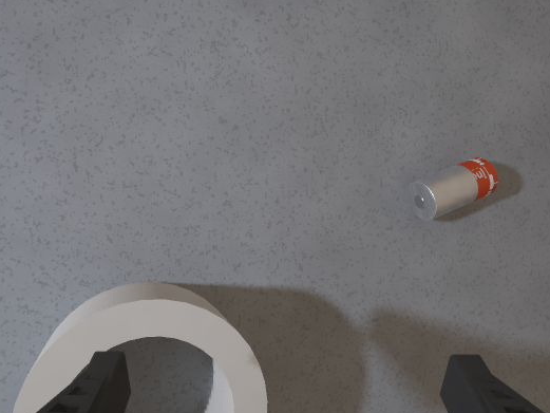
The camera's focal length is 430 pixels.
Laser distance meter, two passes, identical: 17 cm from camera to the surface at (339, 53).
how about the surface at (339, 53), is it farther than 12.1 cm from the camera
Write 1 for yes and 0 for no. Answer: 1
